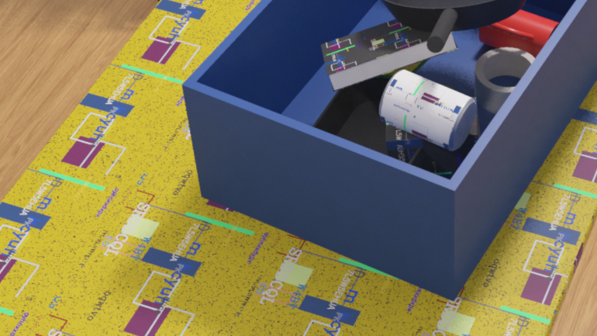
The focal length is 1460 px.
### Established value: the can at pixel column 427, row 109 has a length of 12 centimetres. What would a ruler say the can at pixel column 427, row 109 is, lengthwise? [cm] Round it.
12 centimetres

